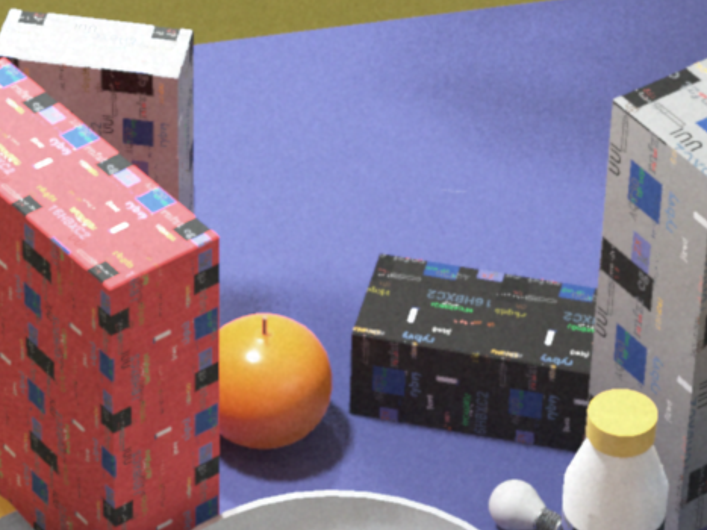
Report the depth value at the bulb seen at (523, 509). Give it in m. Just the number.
1.81

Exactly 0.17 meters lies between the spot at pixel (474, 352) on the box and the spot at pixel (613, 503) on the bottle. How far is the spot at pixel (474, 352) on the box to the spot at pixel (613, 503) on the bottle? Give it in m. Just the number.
0.17

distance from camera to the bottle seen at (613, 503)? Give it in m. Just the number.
1.65

